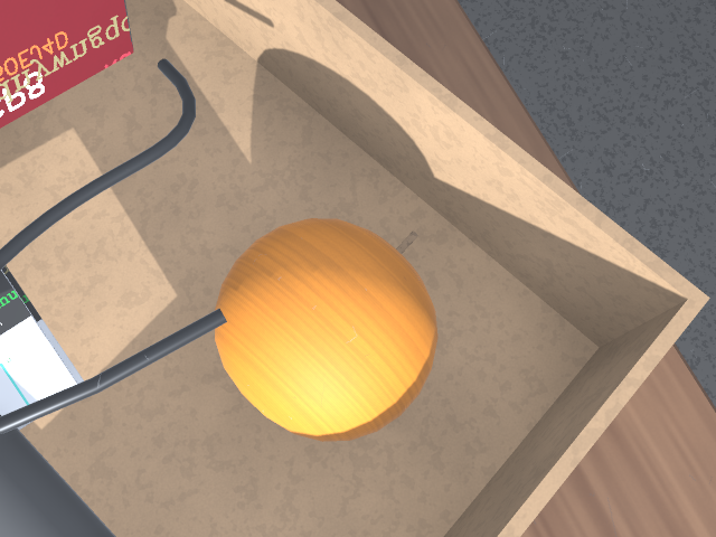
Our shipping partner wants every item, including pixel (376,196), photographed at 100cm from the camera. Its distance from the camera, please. 28.1cm.
